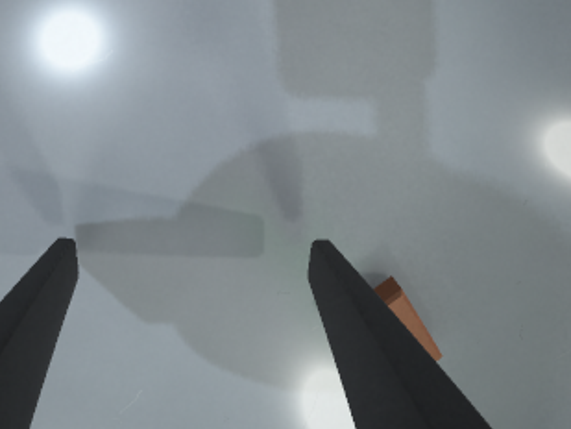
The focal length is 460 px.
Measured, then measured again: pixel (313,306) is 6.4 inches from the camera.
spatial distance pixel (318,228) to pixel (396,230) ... 1.1 inches
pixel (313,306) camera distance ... 6.4 inches
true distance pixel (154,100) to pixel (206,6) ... 1.2 inches
